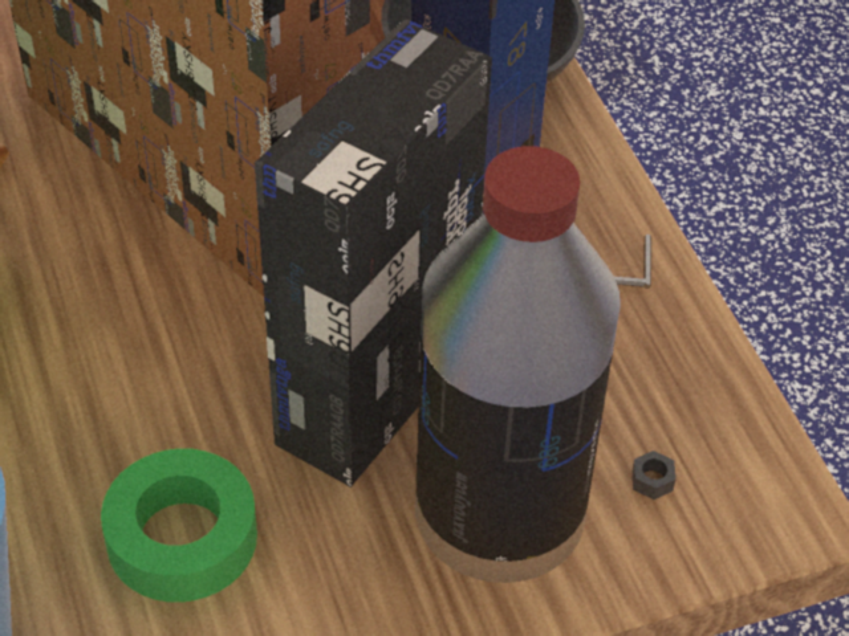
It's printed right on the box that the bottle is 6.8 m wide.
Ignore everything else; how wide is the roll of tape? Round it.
I'd put it at 0.06 m.
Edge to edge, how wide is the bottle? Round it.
That 6.8 m doesn't fit this picture. I'd estimate 0.06 m.
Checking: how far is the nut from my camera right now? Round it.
0.7 m, roughly.
